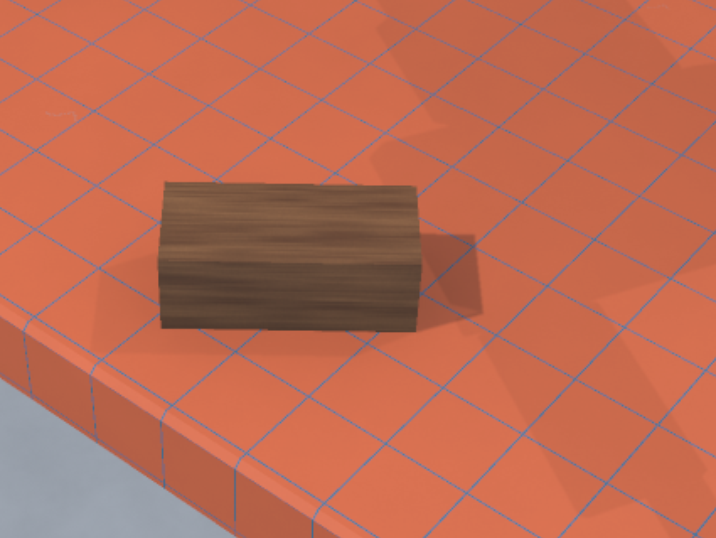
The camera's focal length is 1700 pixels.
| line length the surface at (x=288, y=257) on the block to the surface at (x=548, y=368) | 71 millimetres |
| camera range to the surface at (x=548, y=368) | 431 millimetres |
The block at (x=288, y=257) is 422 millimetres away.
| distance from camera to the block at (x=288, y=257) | 422 millimetres |
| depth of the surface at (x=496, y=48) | 530 millimetres |
